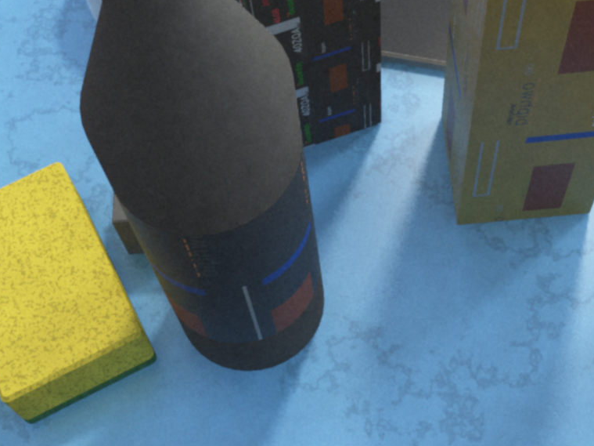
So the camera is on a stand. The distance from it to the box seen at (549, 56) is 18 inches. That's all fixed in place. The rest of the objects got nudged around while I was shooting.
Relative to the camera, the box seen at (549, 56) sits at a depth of 18 inches.
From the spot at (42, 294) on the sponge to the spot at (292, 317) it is 5.6 inches.
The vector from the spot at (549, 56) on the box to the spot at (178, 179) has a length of 7.4 inches.
